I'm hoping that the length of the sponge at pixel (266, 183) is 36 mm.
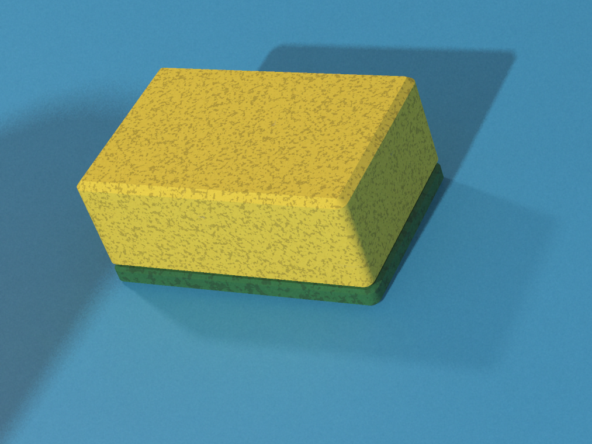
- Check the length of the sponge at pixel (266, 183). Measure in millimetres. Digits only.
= 97
